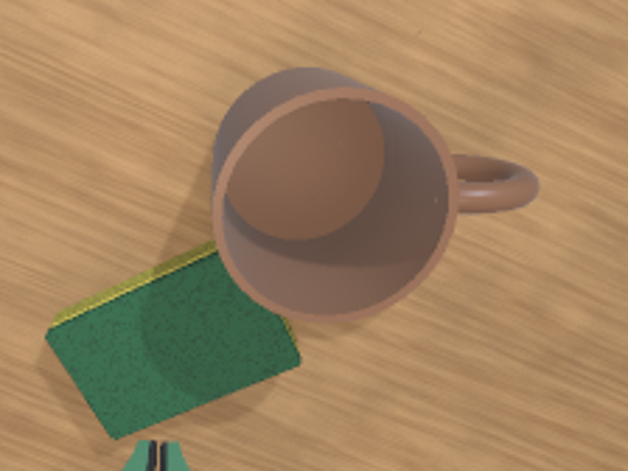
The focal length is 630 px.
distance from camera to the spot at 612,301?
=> About 316 mm.
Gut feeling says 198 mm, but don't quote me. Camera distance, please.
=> About 316 mm.
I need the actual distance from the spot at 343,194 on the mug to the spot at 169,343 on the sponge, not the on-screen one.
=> About 97 mm.
